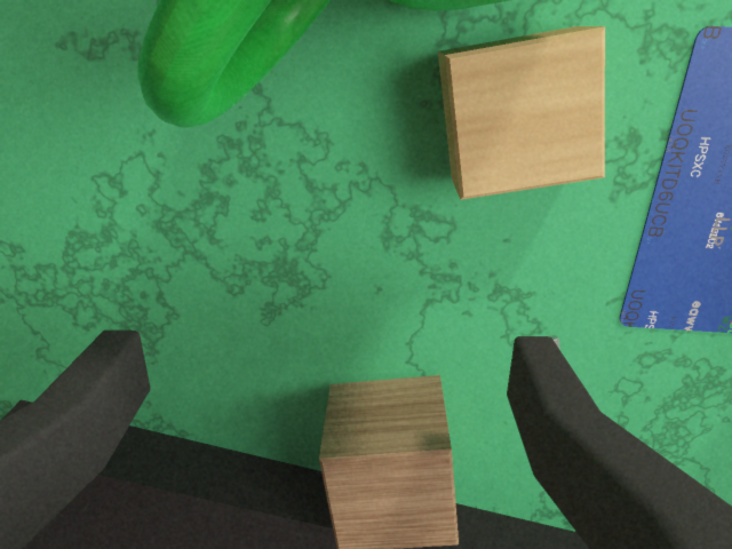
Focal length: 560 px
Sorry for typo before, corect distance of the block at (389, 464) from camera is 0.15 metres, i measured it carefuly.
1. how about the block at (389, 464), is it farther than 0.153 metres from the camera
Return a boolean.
false
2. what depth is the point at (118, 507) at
~0.205 metres
